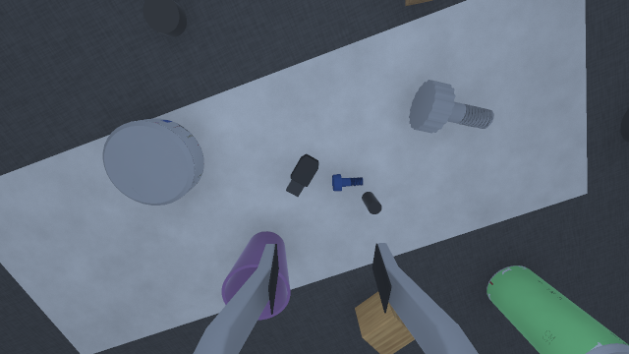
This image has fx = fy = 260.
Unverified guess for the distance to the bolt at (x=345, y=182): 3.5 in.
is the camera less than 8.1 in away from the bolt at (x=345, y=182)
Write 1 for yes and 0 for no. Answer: 0
